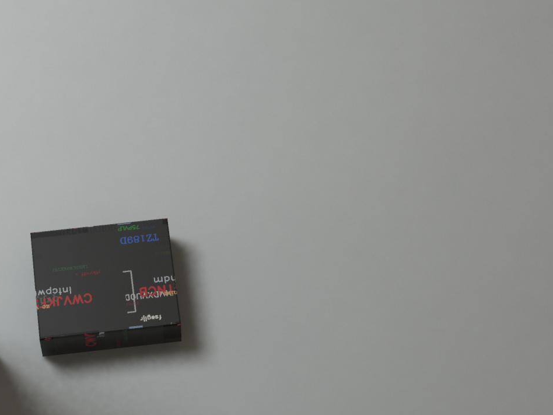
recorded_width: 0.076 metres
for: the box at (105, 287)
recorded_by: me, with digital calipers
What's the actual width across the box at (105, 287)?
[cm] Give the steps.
Actual size ≈ 7.6 cm (as stated)
Answer: 7.6 cm
